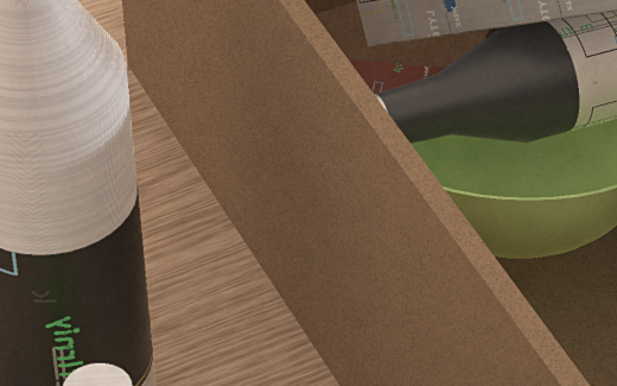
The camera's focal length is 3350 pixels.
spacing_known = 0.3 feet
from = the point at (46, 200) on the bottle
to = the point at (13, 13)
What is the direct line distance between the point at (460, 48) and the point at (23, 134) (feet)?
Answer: 1.4 feet
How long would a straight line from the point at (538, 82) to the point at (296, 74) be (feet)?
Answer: 0.4 feet
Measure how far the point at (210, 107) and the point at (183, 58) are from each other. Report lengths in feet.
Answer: 0.1 feet
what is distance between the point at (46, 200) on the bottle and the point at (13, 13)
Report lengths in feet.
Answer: 0.3 feet
